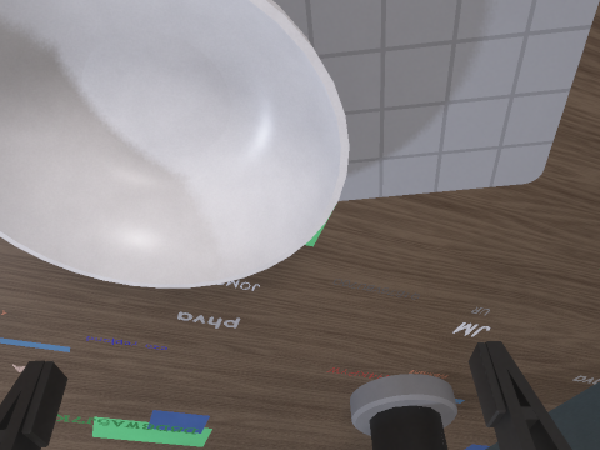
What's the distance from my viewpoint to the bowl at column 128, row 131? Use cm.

21.9cm.

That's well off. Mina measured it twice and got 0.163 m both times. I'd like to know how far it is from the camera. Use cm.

Depth: 16.3cm.

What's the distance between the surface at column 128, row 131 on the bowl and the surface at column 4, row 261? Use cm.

It comes to 9.9cm.

